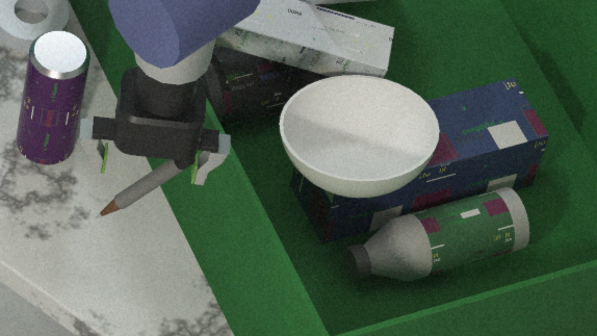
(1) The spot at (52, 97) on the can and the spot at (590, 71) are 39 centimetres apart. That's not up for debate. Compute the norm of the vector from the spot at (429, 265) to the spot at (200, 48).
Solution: 37 centimetres
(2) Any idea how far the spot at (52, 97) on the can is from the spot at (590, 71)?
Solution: 39 centimetres
